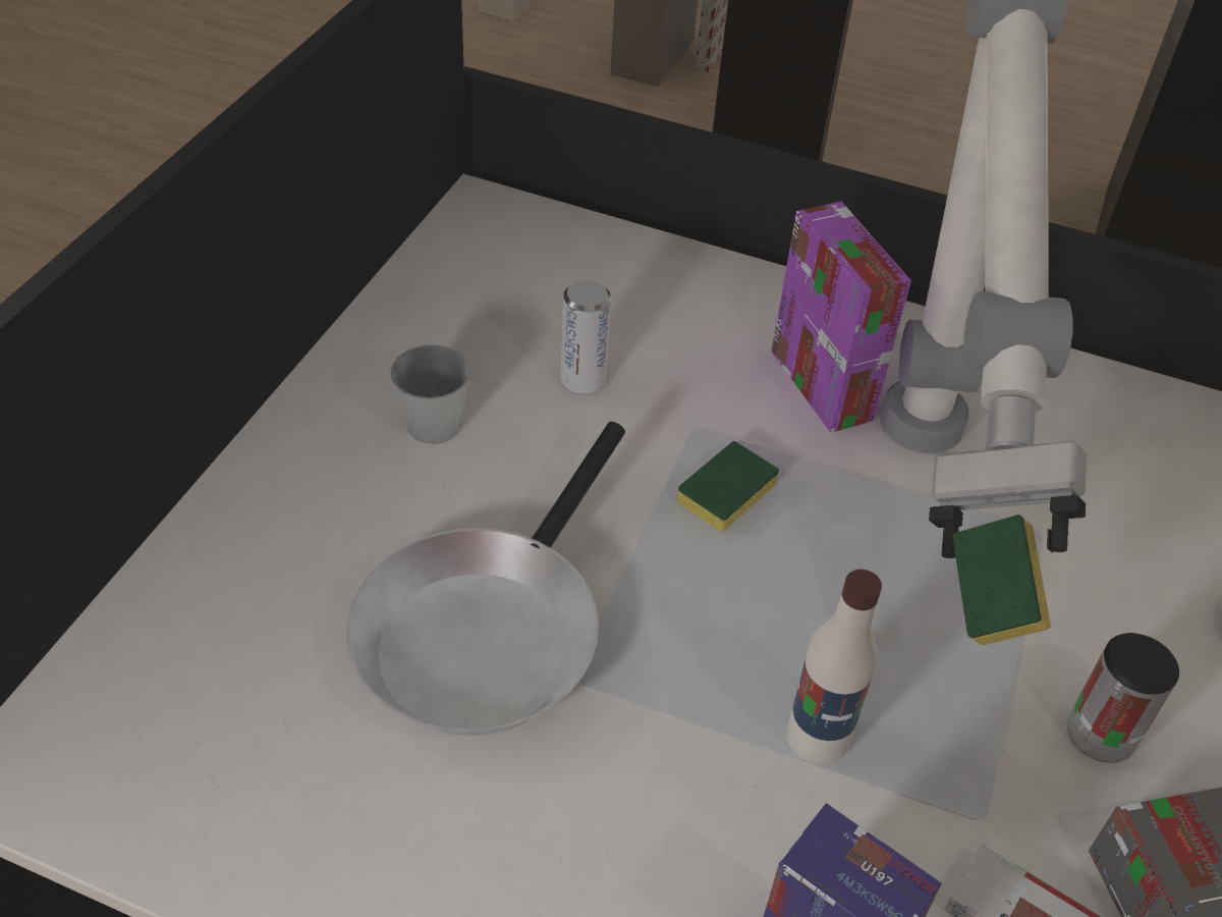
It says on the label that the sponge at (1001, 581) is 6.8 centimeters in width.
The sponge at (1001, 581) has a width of 6.8 centimeters.
